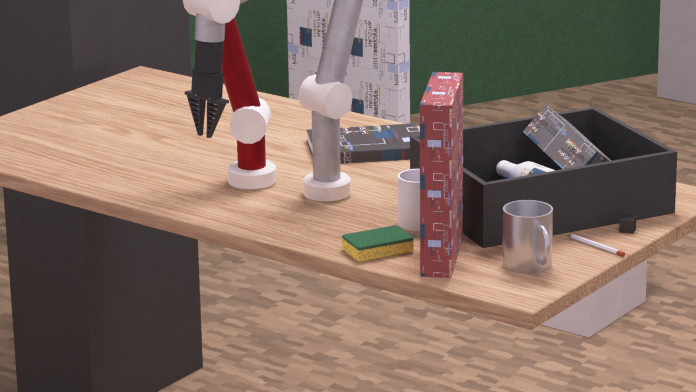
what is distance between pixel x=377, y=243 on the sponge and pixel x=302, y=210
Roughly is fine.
Looks like 1 ft.
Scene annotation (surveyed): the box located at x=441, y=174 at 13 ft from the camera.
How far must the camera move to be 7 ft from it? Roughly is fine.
It works out to 6 ft.
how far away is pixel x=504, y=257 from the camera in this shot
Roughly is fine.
13 ft from the camera.
